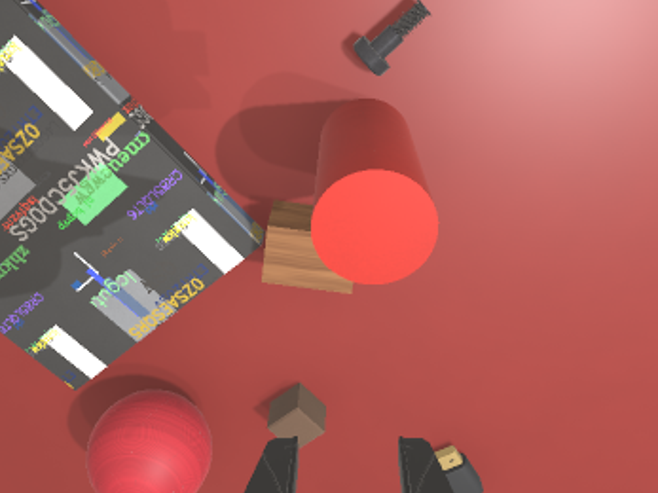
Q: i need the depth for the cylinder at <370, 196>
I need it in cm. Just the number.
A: 17.3
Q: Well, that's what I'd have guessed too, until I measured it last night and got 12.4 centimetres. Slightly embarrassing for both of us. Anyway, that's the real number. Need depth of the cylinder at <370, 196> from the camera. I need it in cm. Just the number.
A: 12.4
